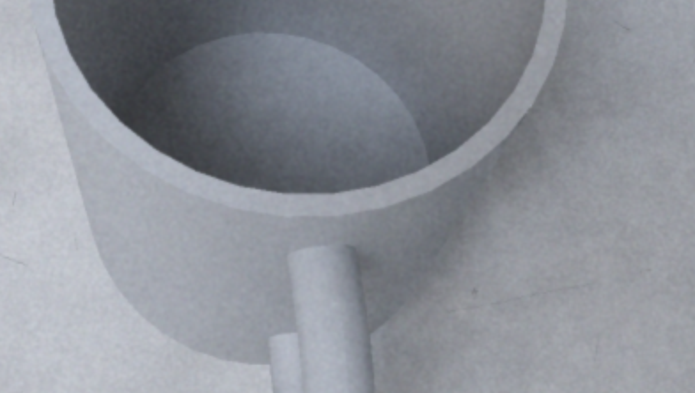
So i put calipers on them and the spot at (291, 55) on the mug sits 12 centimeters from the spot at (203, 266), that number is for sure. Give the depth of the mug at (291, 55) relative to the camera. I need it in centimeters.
Around 36.4 centimeters
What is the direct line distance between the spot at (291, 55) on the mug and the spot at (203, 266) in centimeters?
12 centimeters
